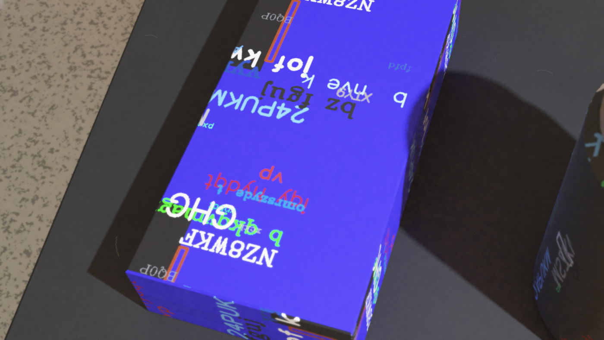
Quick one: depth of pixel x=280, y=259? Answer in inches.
11.5 in
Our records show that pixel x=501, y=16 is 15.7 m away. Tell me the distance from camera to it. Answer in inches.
Roughly 15.7 in. The 15.7 m figure must have the wrong number or unit.
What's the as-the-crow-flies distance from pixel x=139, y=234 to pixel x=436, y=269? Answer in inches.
5 in
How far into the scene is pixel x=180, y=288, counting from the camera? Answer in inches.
11.5 in
